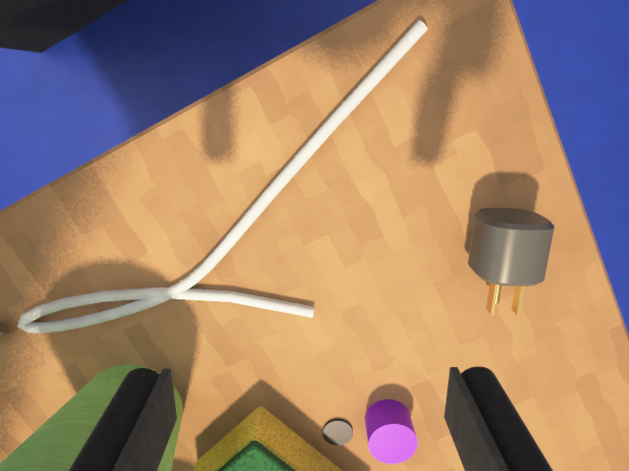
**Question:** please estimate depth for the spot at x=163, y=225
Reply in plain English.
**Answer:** In camera coordinates, the spot at x=163, y=225 has a depth of 238 mm.

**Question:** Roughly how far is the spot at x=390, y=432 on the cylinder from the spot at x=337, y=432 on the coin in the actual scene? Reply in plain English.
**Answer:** Taking depth into account, the spot at x=390, y=432 on the cylinder and the spot at x=337, y=432 on the coin are 37 mm apart.

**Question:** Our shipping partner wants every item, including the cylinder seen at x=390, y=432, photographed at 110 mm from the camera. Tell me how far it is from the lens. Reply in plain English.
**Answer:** Along the camera's viewing axis, the cylinder seen at x=390, y=432 is 251 mm out.

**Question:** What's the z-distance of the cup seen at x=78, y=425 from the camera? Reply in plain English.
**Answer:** Relative to the camera, the cup seen at x=78, y=425 sits at a depth of 204 mm.

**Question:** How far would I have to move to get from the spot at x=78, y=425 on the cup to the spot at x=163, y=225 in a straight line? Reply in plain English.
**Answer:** The spot at x=78, y=425 on the cup and the spot at x=163, y=225 are 99 mm apart.

